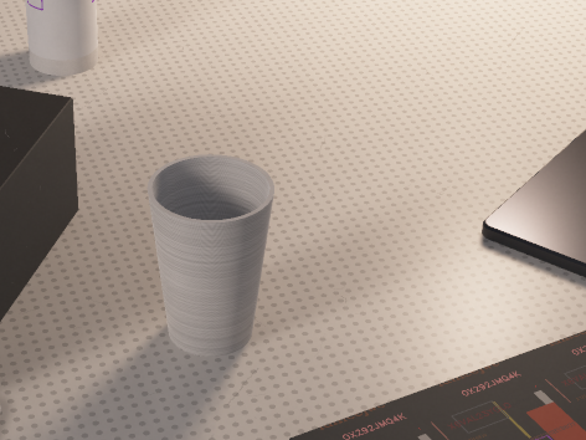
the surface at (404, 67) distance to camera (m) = 1.389
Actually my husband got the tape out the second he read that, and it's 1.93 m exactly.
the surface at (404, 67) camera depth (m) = 1.93
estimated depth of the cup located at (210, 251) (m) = 1.373
